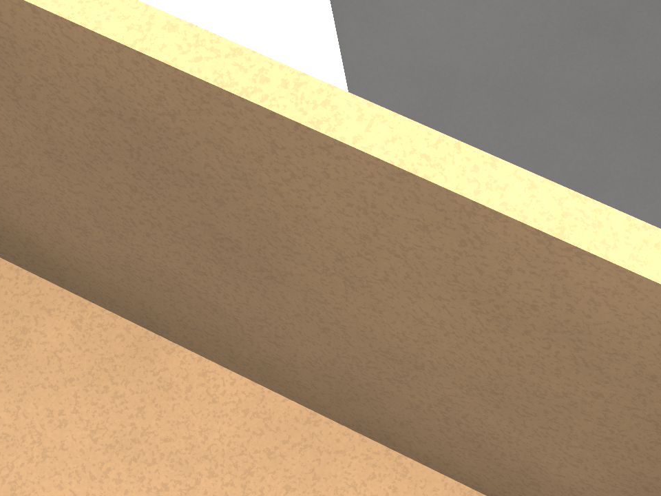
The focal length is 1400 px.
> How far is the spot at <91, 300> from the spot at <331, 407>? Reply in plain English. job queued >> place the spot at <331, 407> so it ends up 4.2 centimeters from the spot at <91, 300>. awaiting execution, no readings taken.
The segment joining the spot at <91, 300> and the spot at <331, 407> has a length of 6.2 centimeters.
